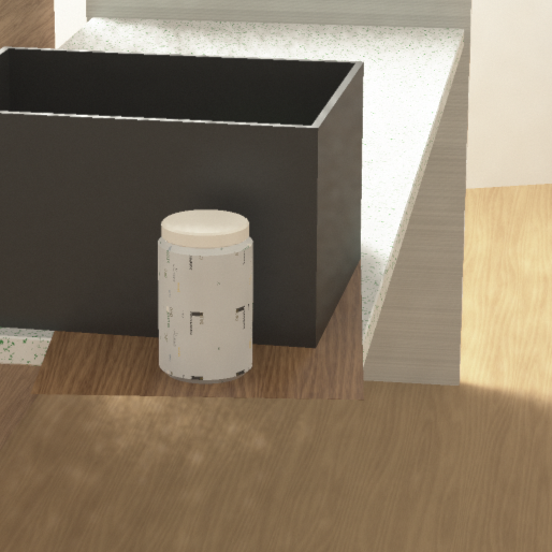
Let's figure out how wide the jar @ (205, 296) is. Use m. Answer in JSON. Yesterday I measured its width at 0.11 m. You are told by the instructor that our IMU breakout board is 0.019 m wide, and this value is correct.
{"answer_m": 0.11}
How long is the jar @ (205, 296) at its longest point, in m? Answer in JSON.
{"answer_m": 0.21}
